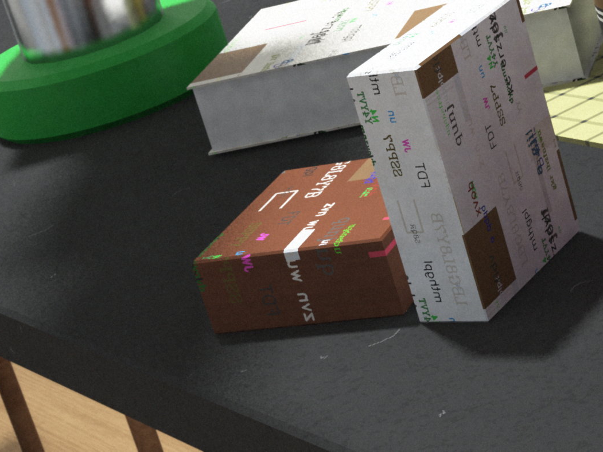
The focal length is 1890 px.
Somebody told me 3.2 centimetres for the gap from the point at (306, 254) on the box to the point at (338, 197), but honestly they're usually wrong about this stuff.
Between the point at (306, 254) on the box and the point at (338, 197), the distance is 4.3 centimetres.
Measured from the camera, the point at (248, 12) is 111.7 centimetres away.
